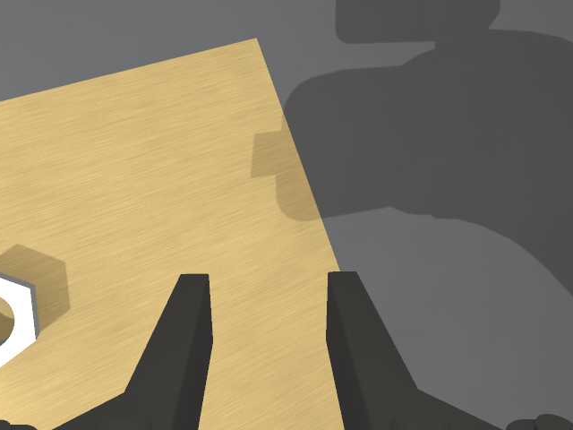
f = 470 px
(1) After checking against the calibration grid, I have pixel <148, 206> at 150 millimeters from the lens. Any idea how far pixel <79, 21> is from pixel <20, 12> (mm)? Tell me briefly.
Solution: Measured point to point, pixel <79, 21> and pixel <20, 12> are 17 millimeters apart.
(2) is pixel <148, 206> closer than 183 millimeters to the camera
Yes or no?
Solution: Yes
